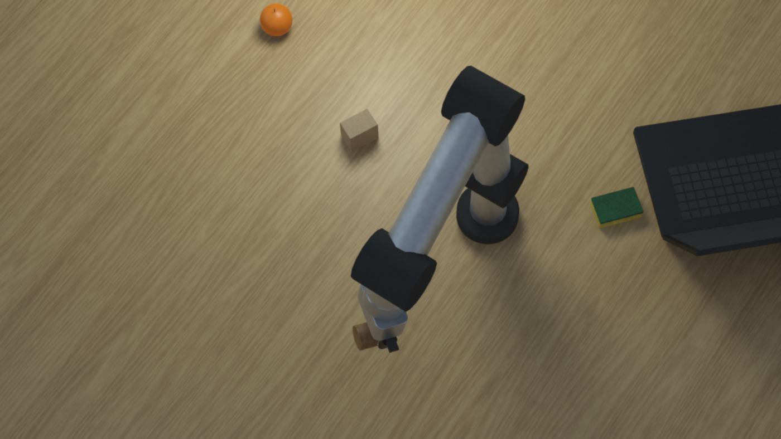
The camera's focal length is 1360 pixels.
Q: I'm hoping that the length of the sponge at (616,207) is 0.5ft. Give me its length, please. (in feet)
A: I make the sponge at (616,207) about 0.3ft.
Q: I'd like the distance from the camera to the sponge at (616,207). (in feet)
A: 8.4ft or so.
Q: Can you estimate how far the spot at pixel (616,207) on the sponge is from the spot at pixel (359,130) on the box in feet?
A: I get 1.7ft.
